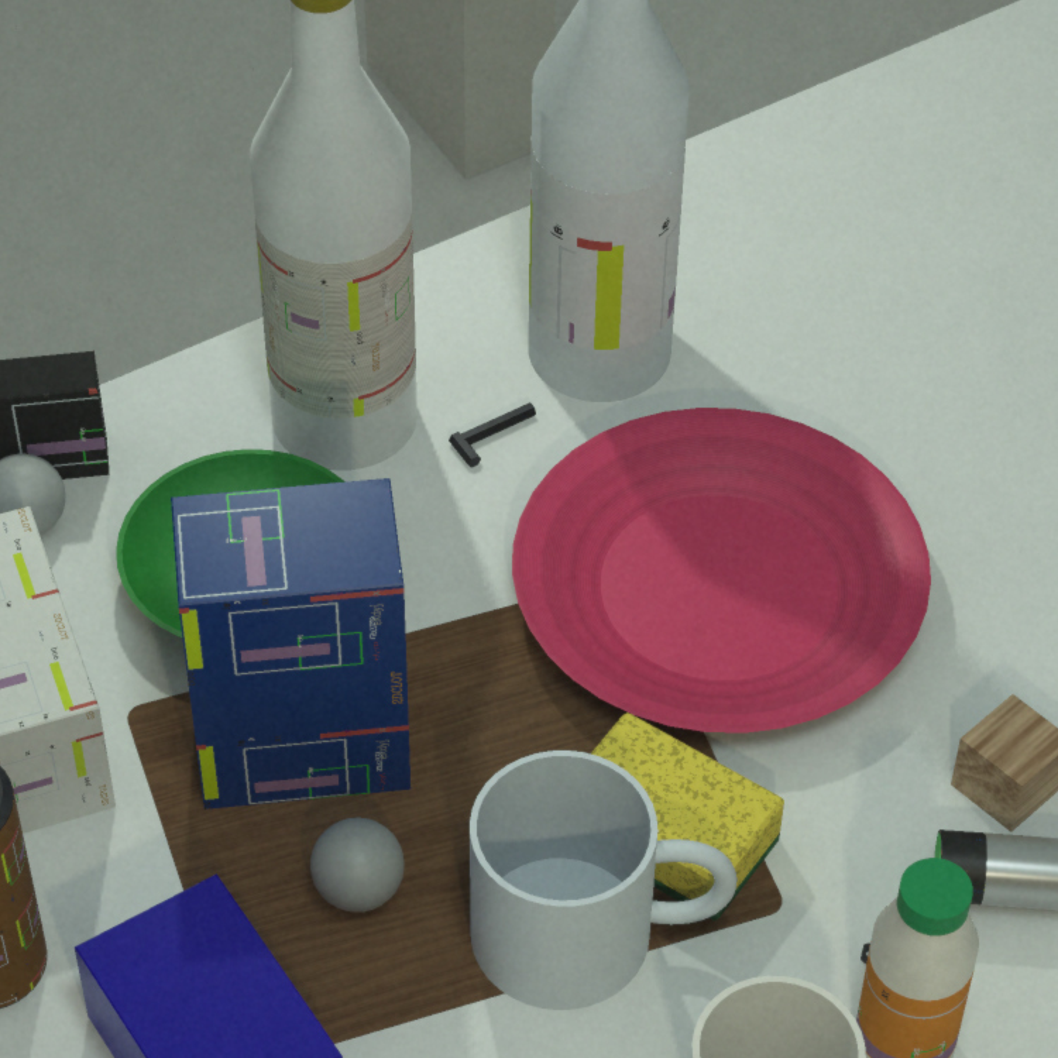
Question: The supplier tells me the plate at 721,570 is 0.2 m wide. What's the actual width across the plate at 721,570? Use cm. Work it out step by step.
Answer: Physical size ≈ 20.0 cm (from the question)
No estimate is needed, so the answer is 20.0 cm.
